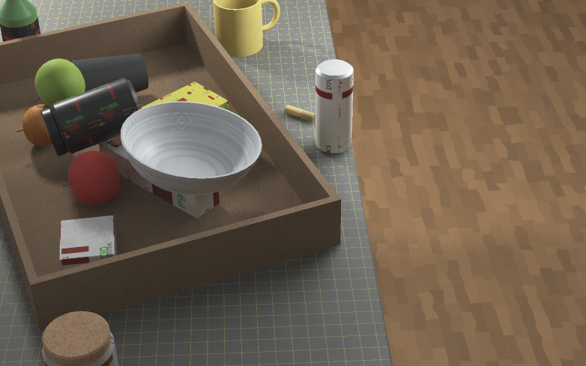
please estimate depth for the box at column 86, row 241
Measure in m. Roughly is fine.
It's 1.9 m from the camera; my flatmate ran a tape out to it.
1.9 m
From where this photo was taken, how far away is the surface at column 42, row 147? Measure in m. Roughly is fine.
Around 2.2 m
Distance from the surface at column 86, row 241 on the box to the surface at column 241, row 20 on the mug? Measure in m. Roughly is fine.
Around 0.8 m
